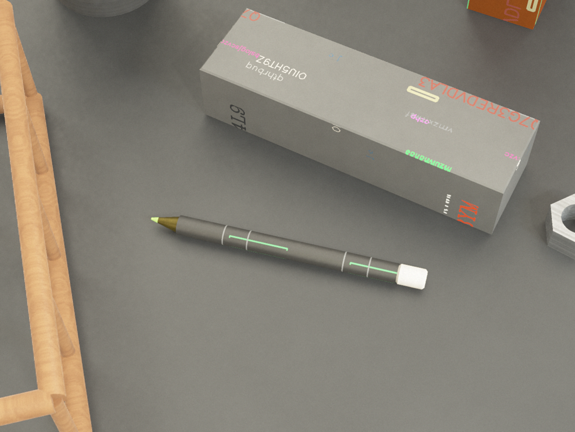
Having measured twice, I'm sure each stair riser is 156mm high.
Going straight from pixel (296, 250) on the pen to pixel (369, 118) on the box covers 72mm.
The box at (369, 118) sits 489mm from the camera.
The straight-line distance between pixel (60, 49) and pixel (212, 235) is 155mm.
